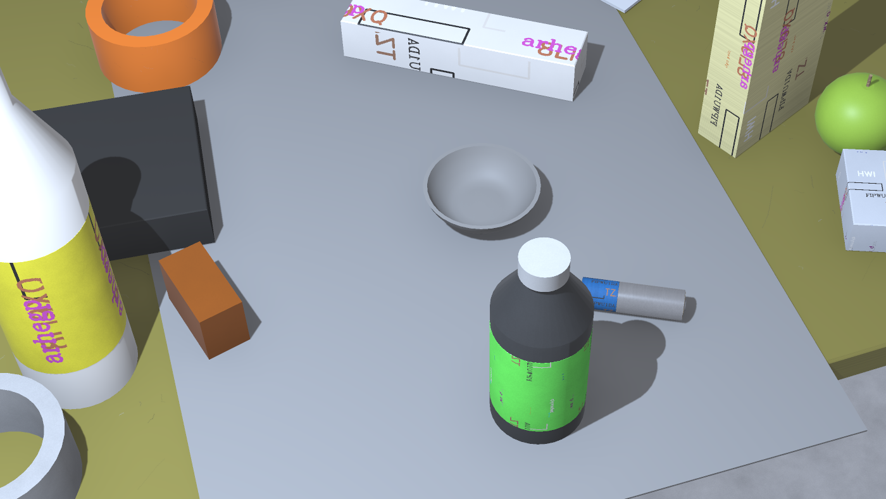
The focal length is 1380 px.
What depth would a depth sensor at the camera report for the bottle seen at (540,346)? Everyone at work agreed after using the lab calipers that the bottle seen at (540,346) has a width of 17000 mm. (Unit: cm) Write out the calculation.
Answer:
17000 mm can't be right, so I'll go by the picture.
Real span ≈ 6.0 cm
Edge pixels: (489, 340), (590, 341)
Span in the image = sqrt((590 - 489)^2 + (341 - 340)^2) = 101 px
Depth = focal length * real span / span in the image = 1380 * 6.0 / 101 = 82.0 cm
